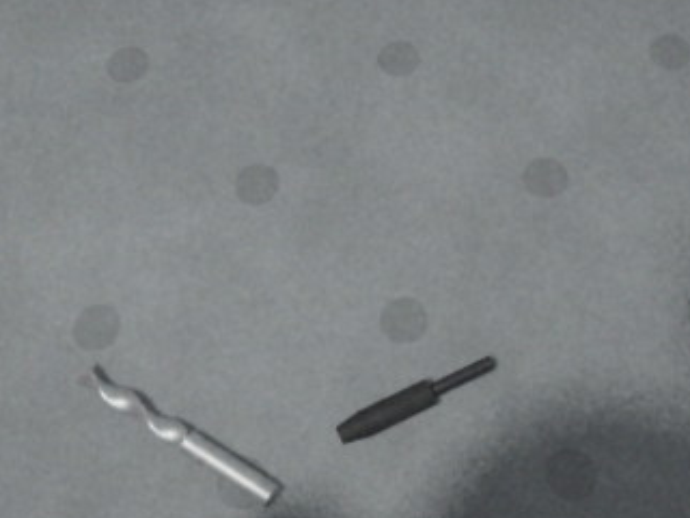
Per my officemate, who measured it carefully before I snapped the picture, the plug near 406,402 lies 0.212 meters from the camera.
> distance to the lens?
No need to estimate: it's 0.212 meters.
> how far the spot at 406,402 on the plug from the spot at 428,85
Straight line: 0.085 meters.
